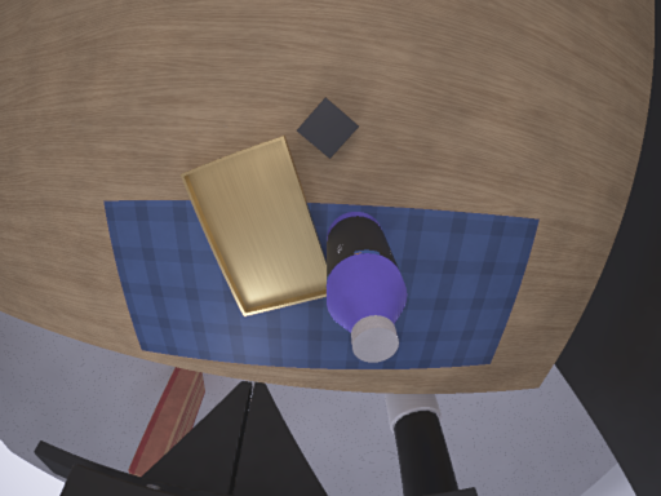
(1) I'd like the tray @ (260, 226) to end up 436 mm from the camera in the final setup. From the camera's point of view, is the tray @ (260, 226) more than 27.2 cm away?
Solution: Yes
